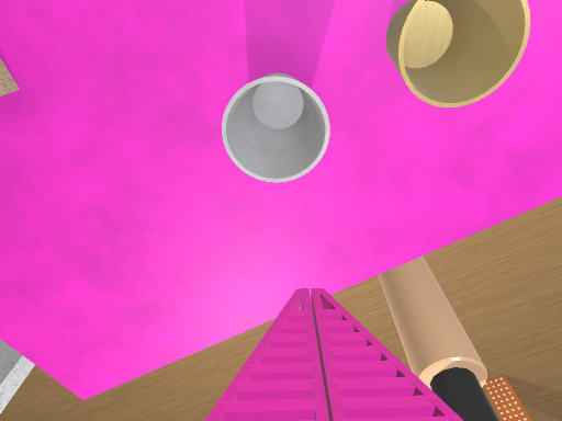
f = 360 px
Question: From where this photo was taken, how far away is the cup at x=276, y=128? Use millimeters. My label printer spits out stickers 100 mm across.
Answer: 330 mm

